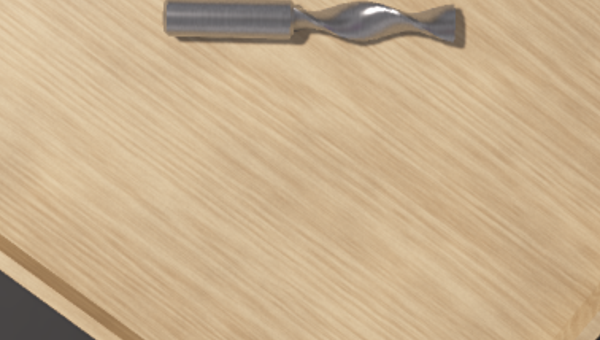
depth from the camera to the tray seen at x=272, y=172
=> Roughly 33.2 cm
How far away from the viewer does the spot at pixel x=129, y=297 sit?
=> Roughly 33.6 cm
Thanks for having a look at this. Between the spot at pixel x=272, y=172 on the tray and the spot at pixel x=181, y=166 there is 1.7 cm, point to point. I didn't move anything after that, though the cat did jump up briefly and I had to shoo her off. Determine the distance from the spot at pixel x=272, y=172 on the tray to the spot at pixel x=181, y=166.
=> 1.7 cm
